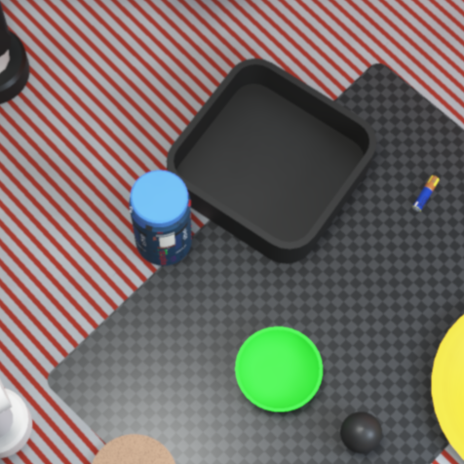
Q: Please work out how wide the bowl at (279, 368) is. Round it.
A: 9 cm
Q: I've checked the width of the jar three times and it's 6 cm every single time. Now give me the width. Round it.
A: 6 cm
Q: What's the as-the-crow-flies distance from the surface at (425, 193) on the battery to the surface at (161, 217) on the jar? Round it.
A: 32 cm
